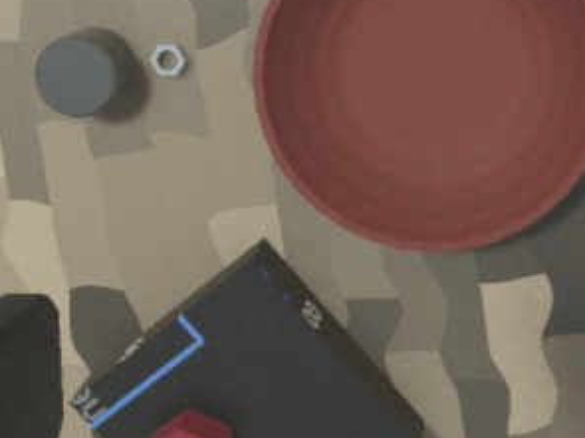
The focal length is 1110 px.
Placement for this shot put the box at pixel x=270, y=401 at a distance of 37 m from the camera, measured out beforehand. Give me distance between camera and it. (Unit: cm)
I think there's been a mix-up: it looks like 37 cm, not 37 m.
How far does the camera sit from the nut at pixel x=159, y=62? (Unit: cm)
about 36.1 cm
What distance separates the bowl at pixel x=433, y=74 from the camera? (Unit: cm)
about 34.7 cm
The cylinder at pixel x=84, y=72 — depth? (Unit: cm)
about 34.6 cm
